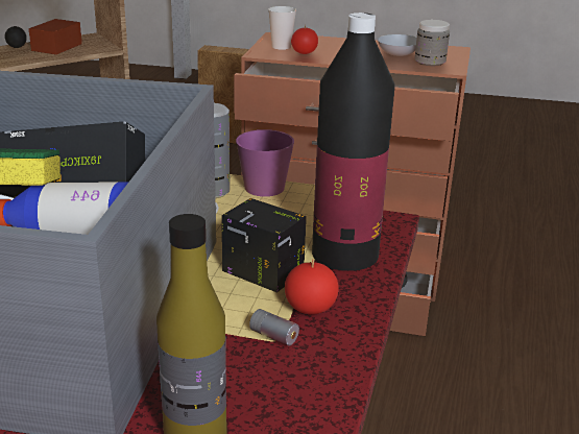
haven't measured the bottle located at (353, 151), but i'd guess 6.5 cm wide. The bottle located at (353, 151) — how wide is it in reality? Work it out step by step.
Depth ~ 97.5 cm
Endpoints: (317, 138), (389, 145)
Size in the image = sqrt((389 - 317)**2 + (145 - 138)**2) = 72 px
Focal length ~ 810 px
Actual size = depth * size in the image / focal length = 97.5 * 72 / 810 = 8.7 cm
